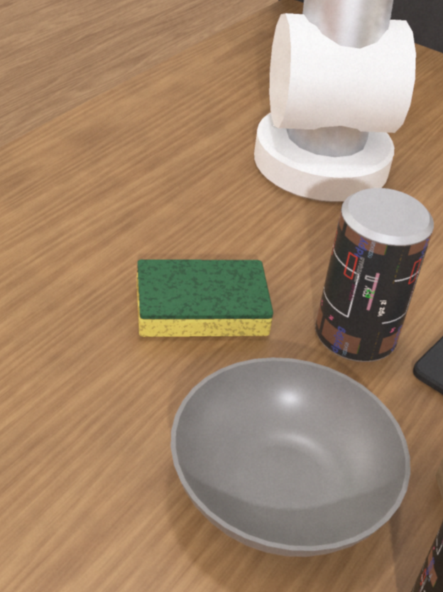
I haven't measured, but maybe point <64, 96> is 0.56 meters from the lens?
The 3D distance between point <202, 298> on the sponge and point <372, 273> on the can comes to 0.137 meters.
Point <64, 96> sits 2.446 meters from the camera.
